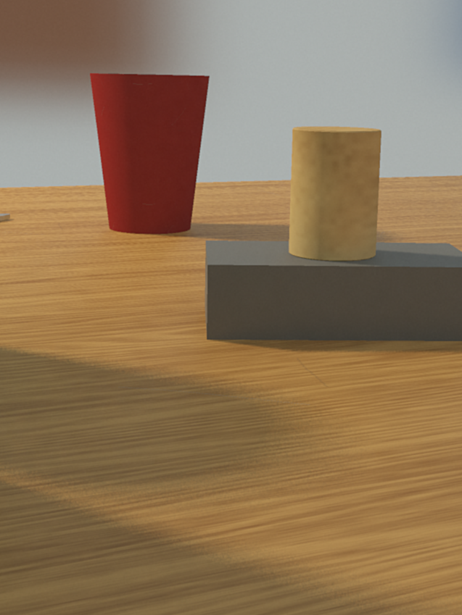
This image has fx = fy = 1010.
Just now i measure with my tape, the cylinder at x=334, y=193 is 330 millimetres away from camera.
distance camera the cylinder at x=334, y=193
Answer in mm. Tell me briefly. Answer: 330 millimetres, going by the figure you gave.
